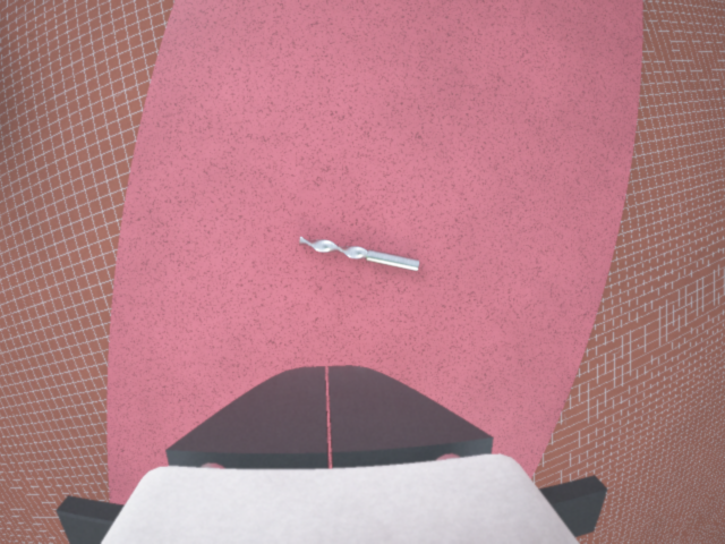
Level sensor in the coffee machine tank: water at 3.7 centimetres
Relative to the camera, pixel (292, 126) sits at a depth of 22.2 centimetres.
